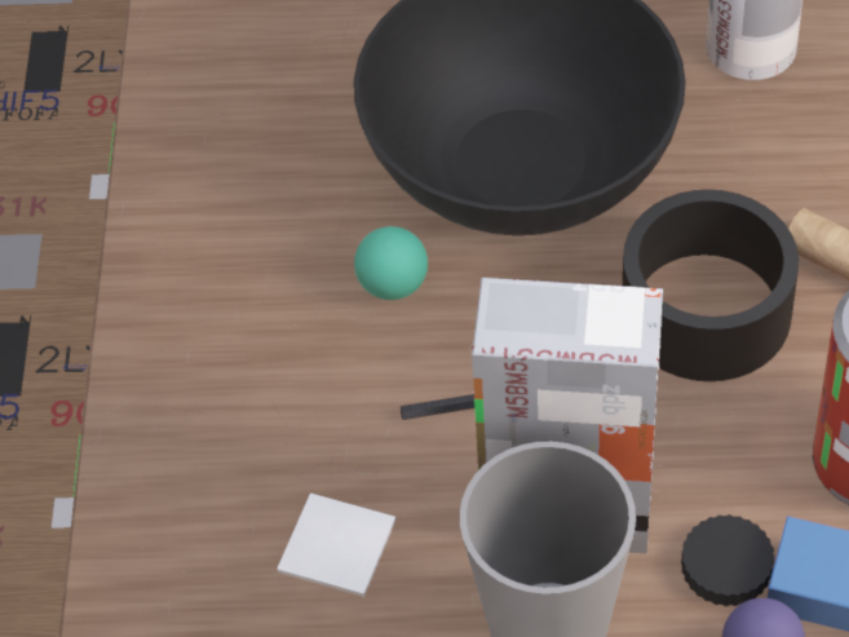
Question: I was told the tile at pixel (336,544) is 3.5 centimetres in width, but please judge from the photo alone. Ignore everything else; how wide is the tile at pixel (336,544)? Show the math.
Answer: Depth ≈ 117.1 cm
Edge pixels: (293, 532), (379, 556)
Apparent size = √((379 - 293)² + (556 - 532)²) = 89 px
Focal length ≈ 2340 px
True size = depth × apparent size / focal length = 117.1 × 89 / 2340 = 4.5 cm
